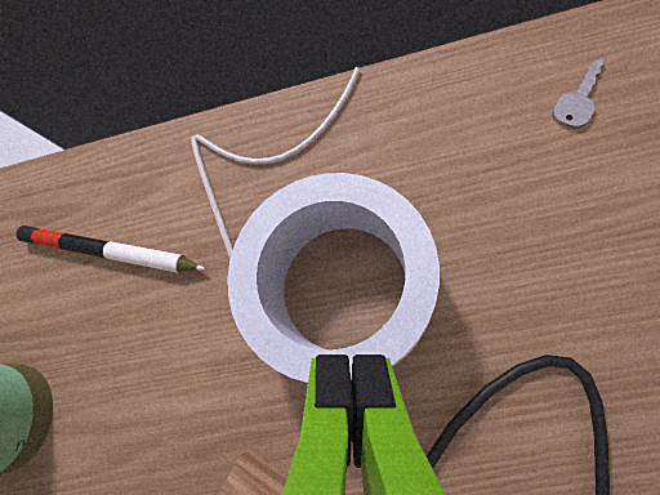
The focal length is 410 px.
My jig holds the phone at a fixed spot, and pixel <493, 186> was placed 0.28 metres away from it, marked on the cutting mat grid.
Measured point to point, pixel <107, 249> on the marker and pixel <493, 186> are 0.283 metres apart.
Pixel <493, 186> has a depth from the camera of 0.28 metres.
